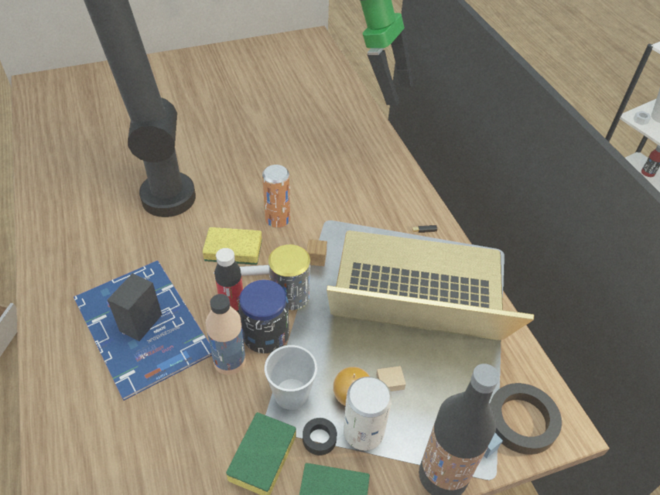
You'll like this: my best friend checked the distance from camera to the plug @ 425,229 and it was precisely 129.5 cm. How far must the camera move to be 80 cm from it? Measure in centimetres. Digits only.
49.5
